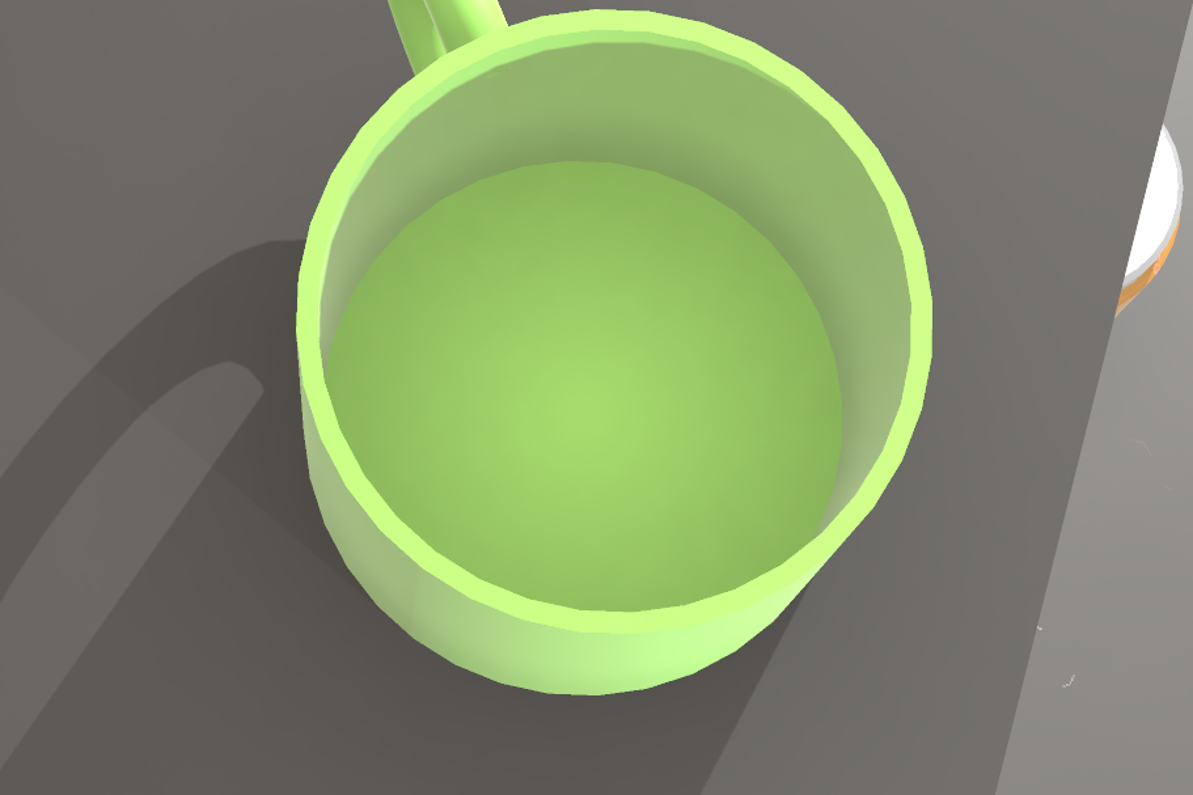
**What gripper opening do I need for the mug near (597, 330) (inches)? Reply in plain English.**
The width of the mug near (597, 330) is 3.5in.

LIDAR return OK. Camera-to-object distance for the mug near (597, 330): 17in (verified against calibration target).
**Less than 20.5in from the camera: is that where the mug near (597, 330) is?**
yes

